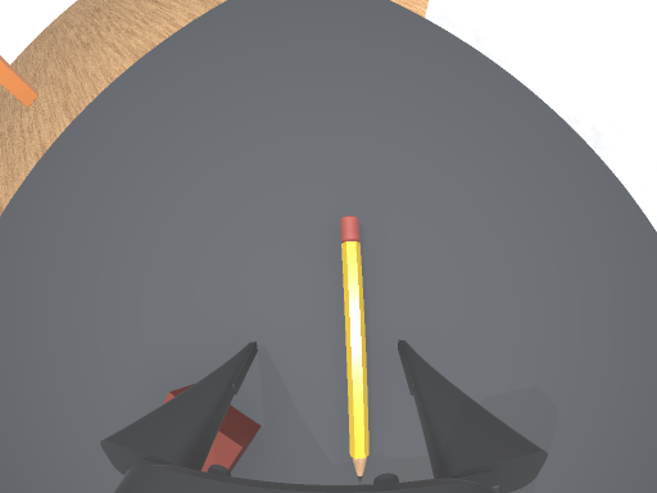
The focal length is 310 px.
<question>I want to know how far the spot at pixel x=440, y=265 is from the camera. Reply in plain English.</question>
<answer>It's about 14.4 cm away.</answer>
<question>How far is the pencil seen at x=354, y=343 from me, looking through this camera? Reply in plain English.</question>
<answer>Maybe 12.9 cm.</answer>
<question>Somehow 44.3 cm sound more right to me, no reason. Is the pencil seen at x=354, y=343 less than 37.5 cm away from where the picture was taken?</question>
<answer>yep</answer>
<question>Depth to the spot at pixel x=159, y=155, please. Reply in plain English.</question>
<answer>The spot at pixel x=159, y=155 sits about 16.8 cm away.</answer>
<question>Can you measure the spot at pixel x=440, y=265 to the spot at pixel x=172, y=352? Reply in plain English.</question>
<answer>14.1 cm</answer>
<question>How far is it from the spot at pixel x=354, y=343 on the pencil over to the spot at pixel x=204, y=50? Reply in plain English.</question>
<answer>22.8 cm or so.</answer>
